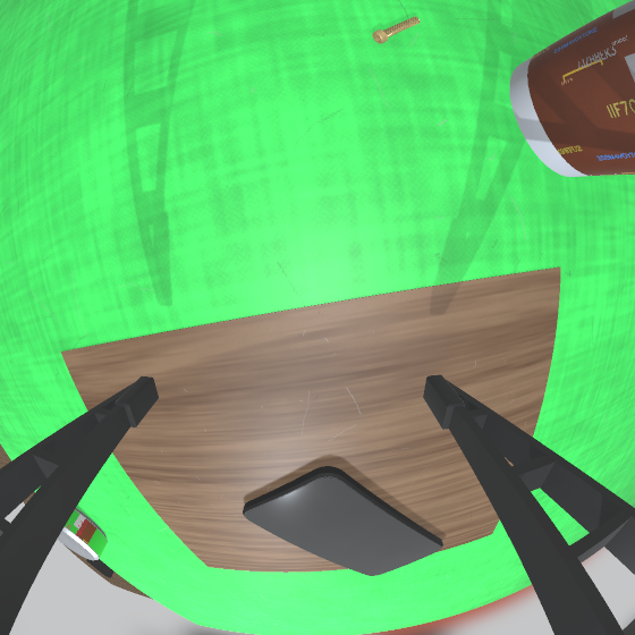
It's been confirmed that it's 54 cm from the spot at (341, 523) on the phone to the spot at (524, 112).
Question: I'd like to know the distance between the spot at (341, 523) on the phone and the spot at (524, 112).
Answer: 54 cm

